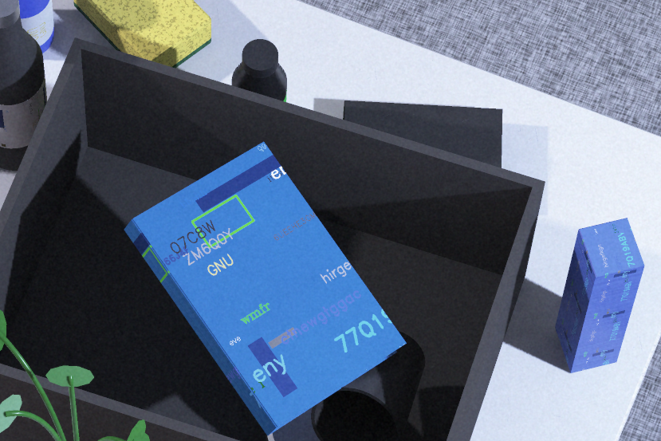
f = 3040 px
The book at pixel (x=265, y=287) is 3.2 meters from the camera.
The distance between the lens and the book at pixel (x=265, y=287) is 3.2 meters.
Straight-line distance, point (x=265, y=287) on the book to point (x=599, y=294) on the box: 0.36 meters.
